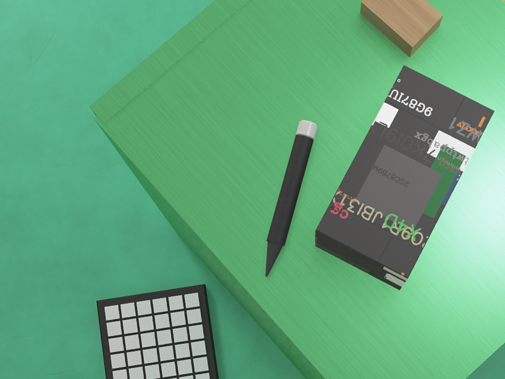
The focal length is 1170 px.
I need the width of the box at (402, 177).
70 millimetres
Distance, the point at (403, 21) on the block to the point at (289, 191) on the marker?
151 millimetres
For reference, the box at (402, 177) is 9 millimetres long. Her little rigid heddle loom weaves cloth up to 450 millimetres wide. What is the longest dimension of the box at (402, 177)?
9 millimetres can't be right. It looks like about 141 millimetres.
